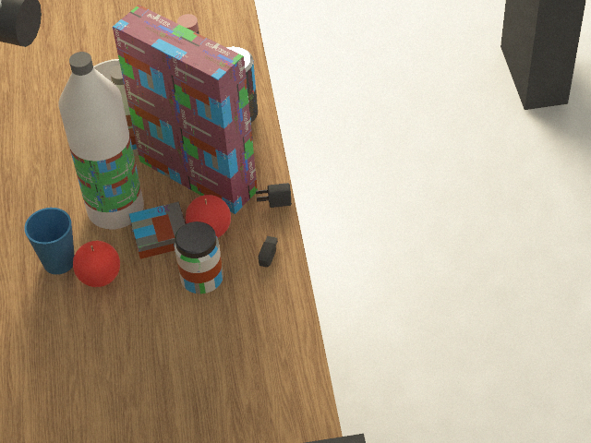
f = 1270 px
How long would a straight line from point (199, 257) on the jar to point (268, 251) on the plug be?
0.13 metres

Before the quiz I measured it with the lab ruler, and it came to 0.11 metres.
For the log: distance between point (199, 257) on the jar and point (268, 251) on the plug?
0.11 metres

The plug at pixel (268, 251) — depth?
1.58 metres

